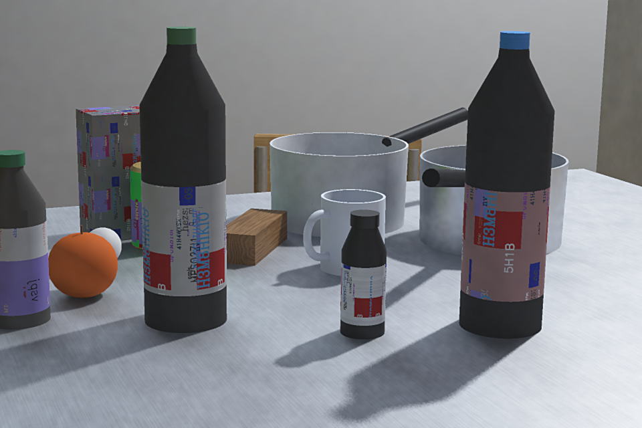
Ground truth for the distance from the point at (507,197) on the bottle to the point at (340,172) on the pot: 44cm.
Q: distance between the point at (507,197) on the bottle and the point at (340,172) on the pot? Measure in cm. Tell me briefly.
Based on your figure, 44cm.
